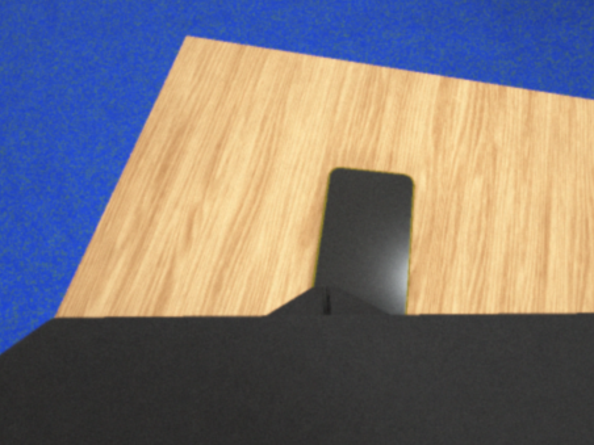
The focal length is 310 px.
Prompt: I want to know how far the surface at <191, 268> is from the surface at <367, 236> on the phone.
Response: 14.1 cm

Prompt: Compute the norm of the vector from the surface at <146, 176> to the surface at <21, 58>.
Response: 154.8 cm

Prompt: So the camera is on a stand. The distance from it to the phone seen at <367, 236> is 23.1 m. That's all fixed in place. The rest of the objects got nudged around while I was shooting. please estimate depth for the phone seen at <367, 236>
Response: 23.1 m can't be right. It looks like about 23.1 cm.

